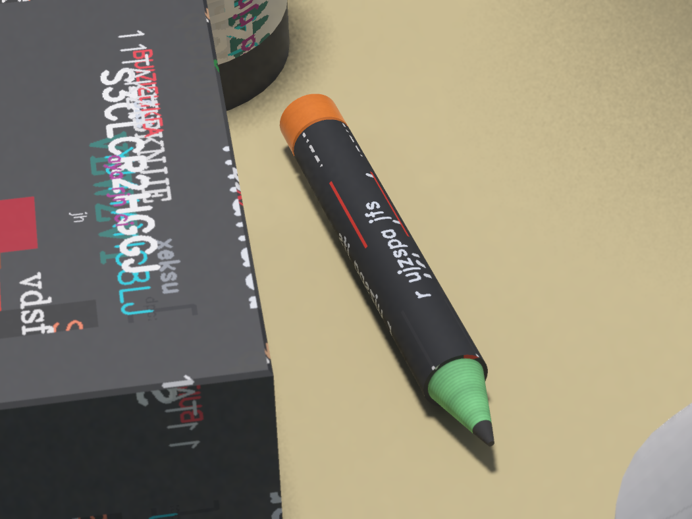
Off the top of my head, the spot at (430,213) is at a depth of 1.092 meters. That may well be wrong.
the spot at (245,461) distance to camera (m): 0.375
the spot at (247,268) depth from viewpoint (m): 0.38
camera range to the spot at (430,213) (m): 0.508
